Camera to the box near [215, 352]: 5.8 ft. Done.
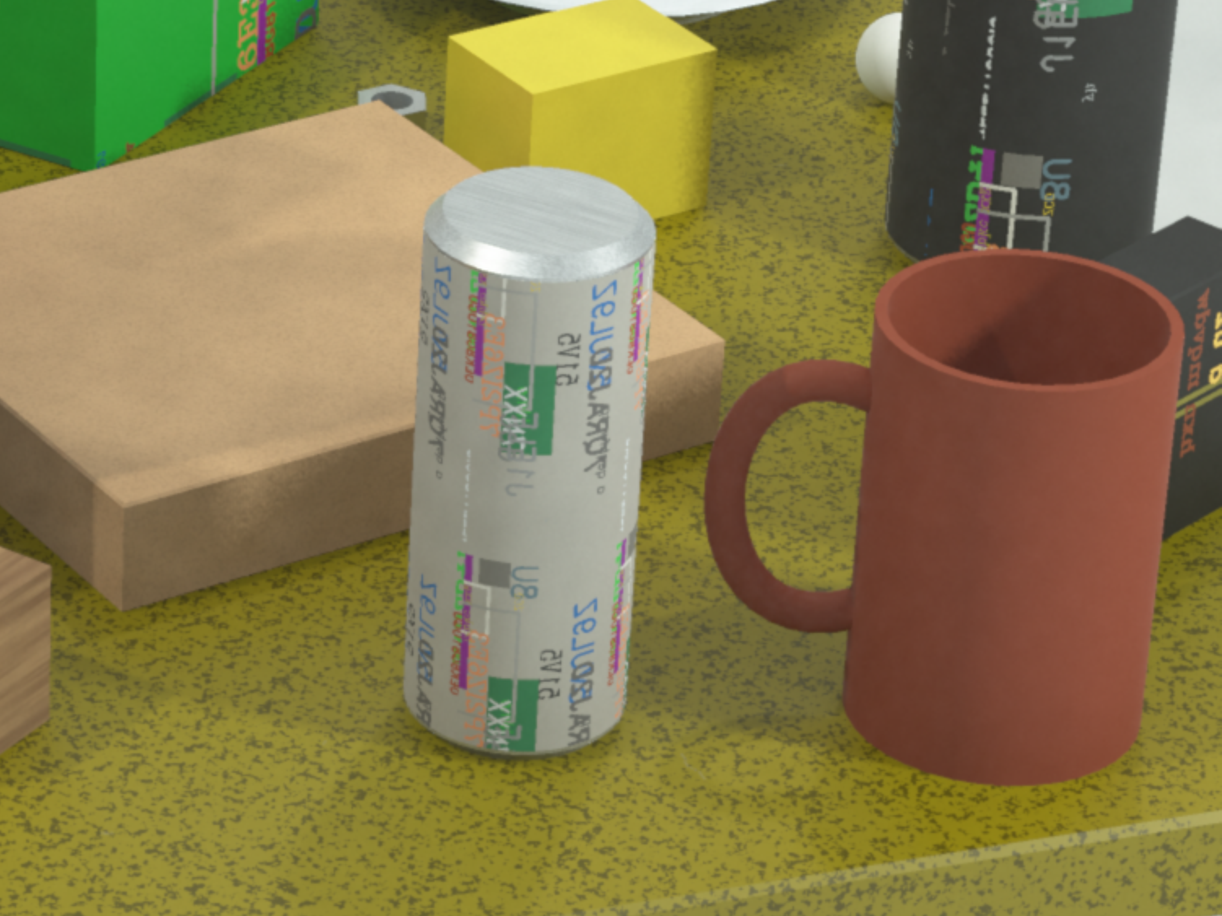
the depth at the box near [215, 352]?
According to the information above, 5.8 ft.

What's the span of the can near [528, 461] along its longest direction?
It's 0.6 ft long.

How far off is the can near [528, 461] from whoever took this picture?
The depth is 5.2 ft.

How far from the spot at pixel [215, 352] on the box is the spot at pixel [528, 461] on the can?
I get 0.7 ft.

